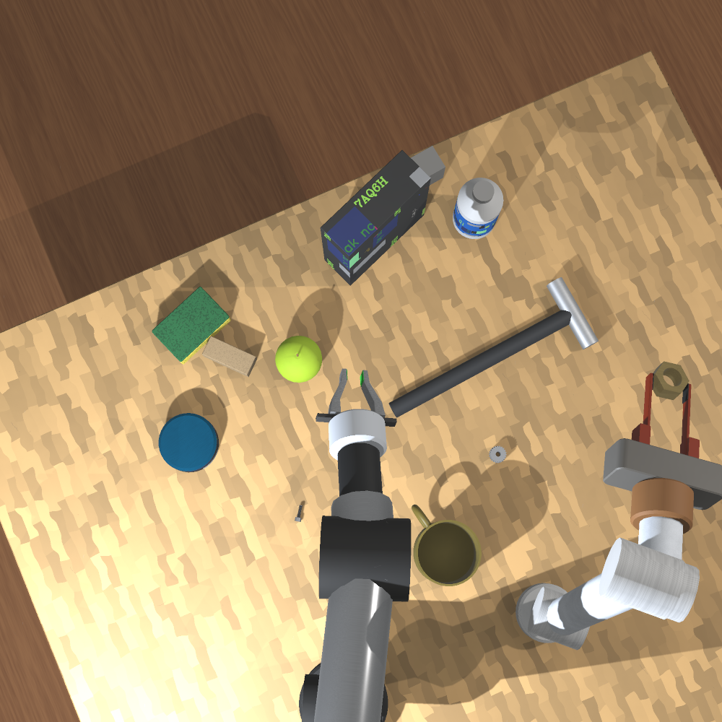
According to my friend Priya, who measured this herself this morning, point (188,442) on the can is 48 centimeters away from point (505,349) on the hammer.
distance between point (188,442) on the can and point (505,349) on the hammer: 48 centimeters.
